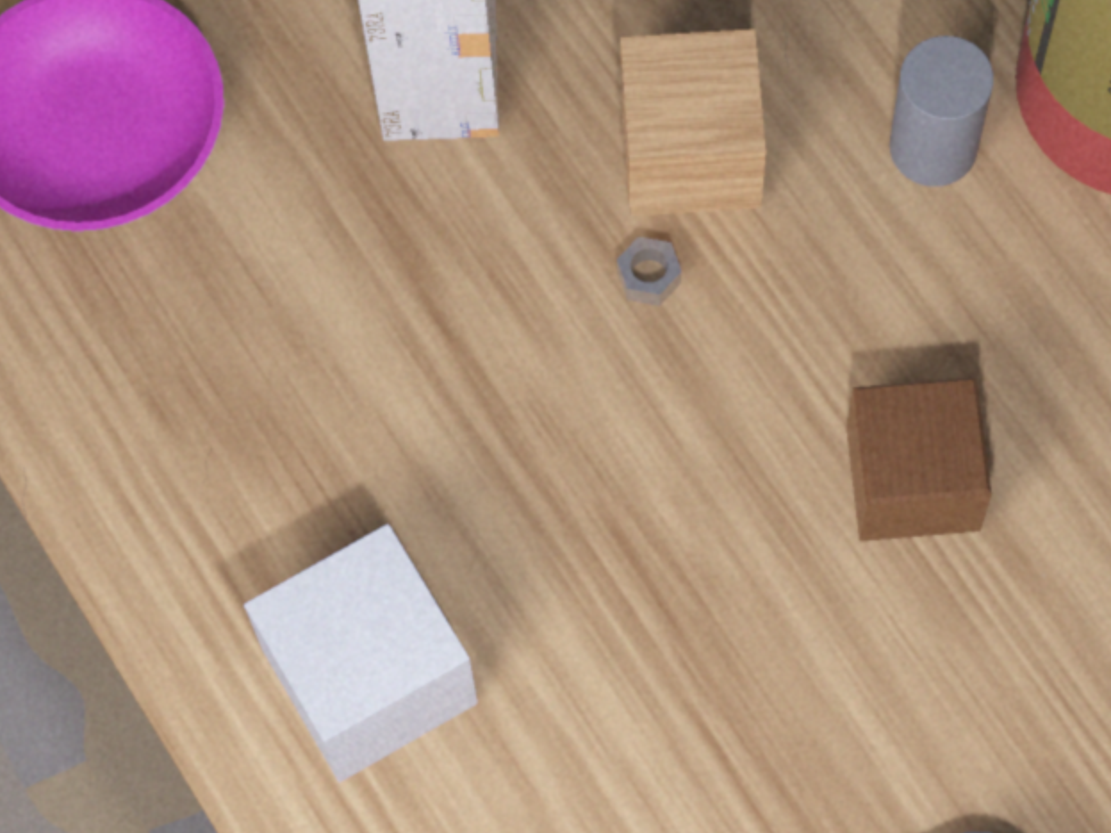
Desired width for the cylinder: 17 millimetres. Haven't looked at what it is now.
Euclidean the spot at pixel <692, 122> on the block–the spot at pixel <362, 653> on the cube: 210 millimetres.
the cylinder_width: 29 millimetres.
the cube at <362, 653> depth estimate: 982 millimetres.
